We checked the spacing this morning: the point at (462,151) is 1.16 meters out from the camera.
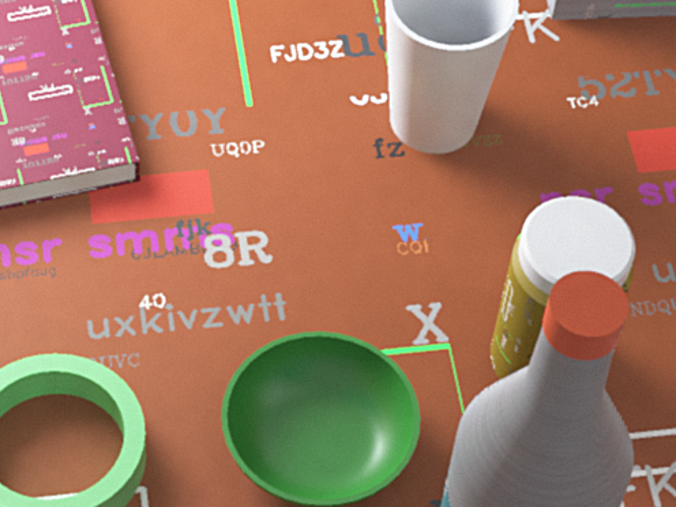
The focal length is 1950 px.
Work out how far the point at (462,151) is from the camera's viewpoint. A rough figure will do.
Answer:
1.16 meters.
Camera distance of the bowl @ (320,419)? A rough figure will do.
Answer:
1.05 meters.
